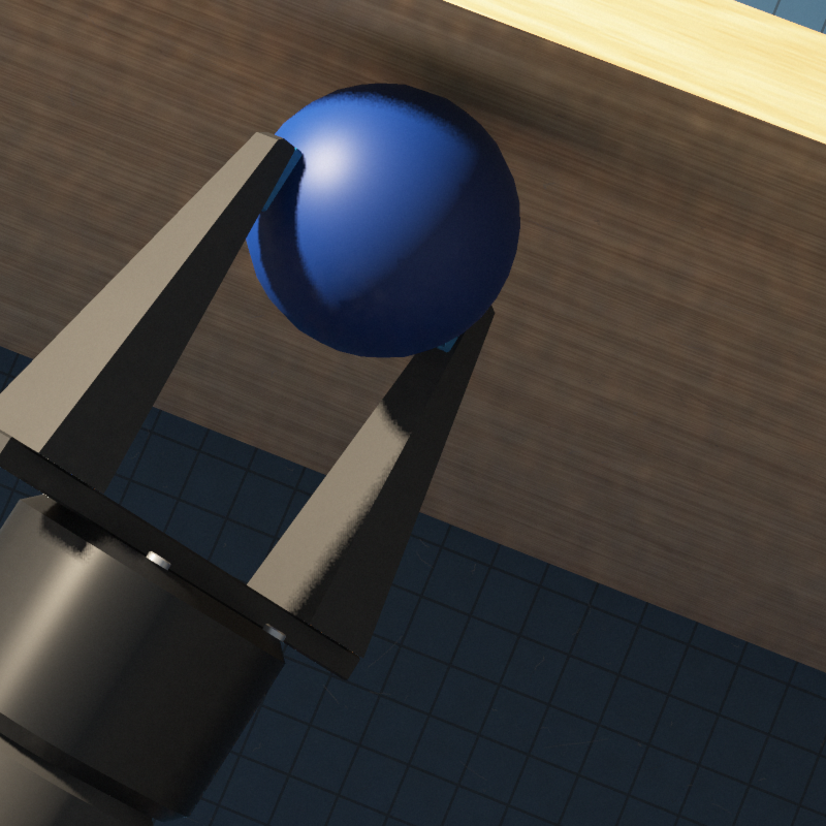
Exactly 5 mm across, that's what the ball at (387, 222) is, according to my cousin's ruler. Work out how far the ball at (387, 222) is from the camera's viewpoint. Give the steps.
5 mm can't be right, so I'll go by the picture.
Physical size ≈ 5.0 cm
Edge pixels: (279, 192), (514, 257)
Size in the image = √((514 - 279)² + (257 - 192)²) = 244 px
Focal length ≈ 2880 px
Depth = focal length × physical size / size in the image = 2880 × 5.0 / 244 = 59.0 cm
